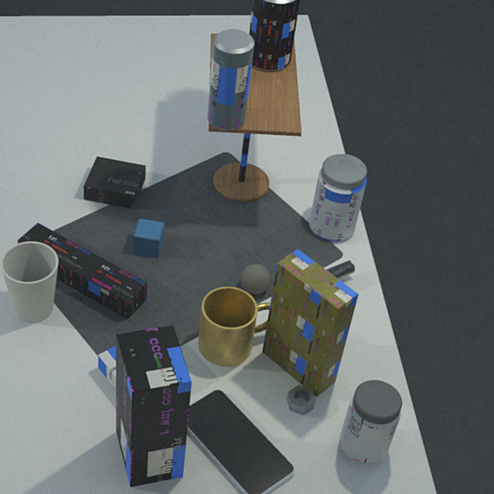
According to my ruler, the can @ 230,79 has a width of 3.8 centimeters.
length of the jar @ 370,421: 8 centimeters
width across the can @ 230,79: 3.8 centimeters
